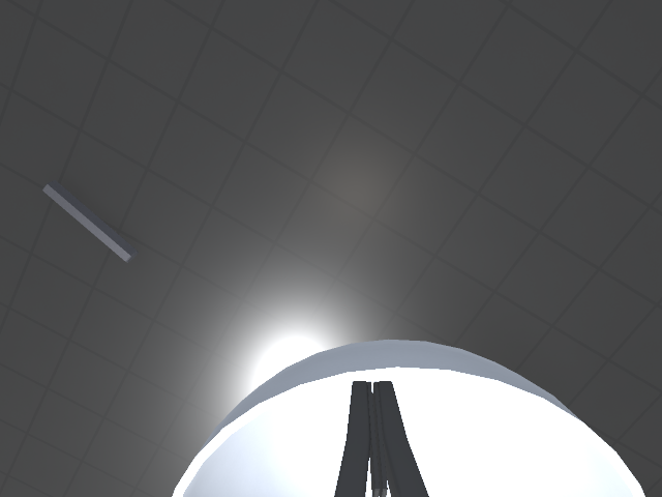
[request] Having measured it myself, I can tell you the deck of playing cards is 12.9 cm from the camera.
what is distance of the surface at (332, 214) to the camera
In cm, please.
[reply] 16.9 centimetres
